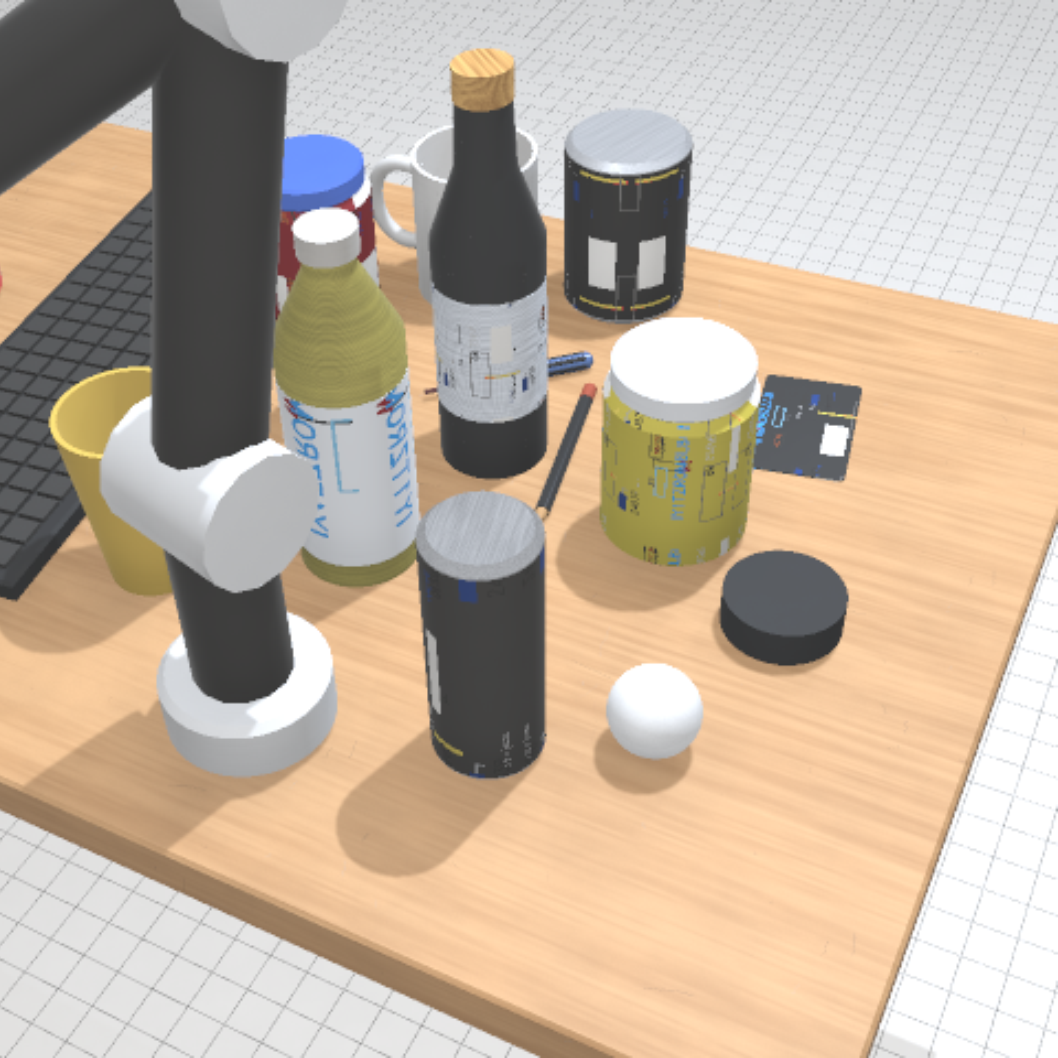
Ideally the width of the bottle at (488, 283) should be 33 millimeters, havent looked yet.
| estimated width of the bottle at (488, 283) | 57 millimeters |
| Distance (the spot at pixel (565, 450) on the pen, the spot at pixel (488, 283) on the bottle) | 127 millimeters |
